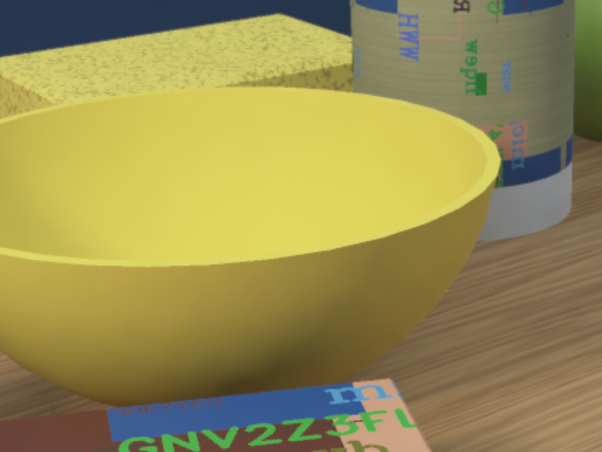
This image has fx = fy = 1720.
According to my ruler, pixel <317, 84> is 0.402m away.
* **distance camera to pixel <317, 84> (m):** 0.402
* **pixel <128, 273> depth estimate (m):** 0.243
